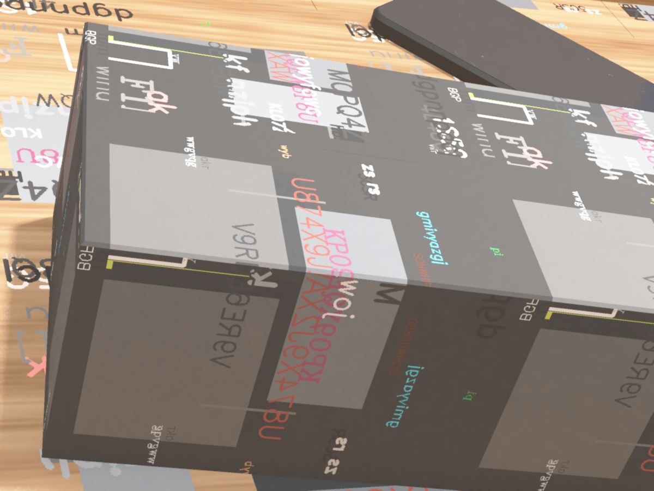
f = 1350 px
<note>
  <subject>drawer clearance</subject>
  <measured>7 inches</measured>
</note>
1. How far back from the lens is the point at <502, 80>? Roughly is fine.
21 inches
